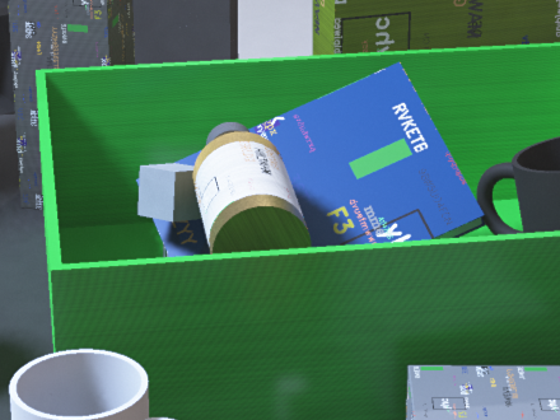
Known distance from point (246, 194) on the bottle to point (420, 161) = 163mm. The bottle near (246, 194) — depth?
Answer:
Approximately 1015mm
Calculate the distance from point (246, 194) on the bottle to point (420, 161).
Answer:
163mm
